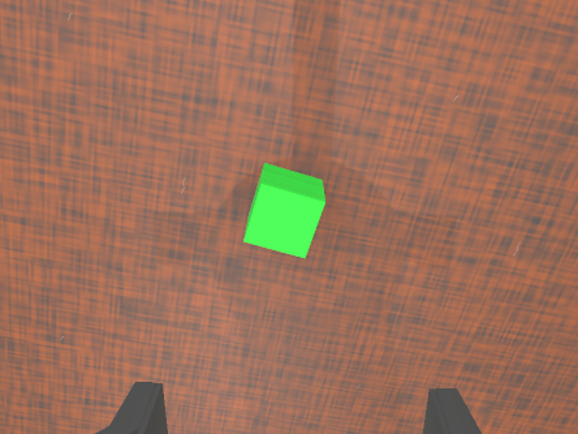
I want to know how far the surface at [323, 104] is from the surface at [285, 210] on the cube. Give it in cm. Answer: 7.1 cm
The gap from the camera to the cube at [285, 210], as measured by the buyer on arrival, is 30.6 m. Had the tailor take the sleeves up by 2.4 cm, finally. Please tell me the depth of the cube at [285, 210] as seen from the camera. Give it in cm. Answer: Roughly 30.6 cm. The 30.6 m figure must have the wrong number or unit.
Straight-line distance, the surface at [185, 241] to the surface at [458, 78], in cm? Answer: 20.9 cm
